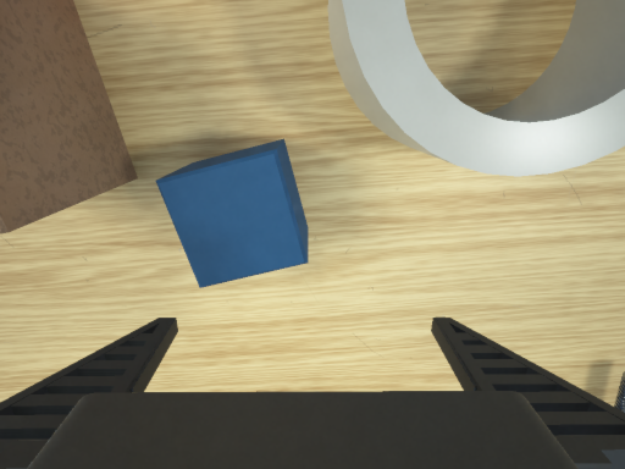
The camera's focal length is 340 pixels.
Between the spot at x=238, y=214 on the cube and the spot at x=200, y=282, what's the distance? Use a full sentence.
A straight line from the spot at x=238, y=214 on the cube to the spot at x=200, y=282 would be 29 mm long.
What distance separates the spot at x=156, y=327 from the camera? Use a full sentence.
Relative to the camera, the spot at x=156, y=327 sits at a depth of 101 mm.
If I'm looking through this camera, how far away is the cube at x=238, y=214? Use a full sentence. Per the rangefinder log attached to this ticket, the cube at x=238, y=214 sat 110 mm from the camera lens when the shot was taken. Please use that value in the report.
The distance from the camera to the cube at x=238, y=214 is 110 mm.
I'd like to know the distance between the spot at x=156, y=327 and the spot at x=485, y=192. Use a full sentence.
The vector from the spot at x=156, y=327 to the spot at x=485, y=192 has a length of 137 mm.
